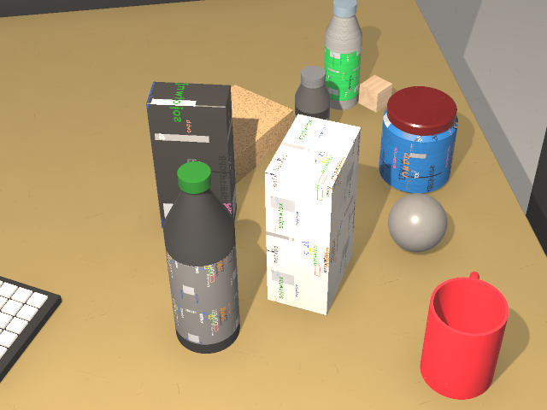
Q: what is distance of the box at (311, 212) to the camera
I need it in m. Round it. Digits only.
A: 0.9
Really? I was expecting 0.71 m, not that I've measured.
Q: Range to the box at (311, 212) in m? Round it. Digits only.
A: 0.9
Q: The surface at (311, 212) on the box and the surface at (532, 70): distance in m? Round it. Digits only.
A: 1.96
